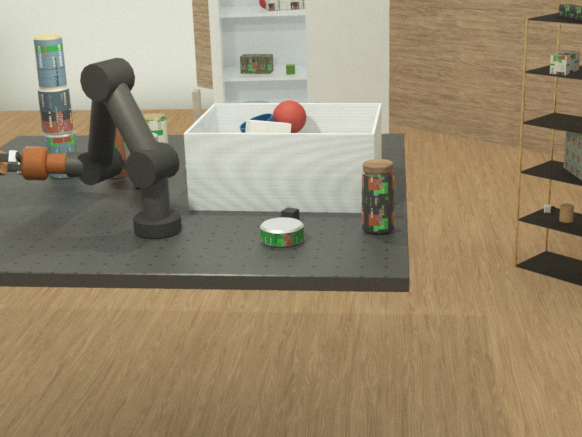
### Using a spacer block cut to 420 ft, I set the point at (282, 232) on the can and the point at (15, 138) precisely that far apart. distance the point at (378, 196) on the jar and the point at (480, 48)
13.1 ft.

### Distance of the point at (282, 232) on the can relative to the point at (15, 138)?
It looks closer to 4 ft, so I'd double-check that 420 ft.

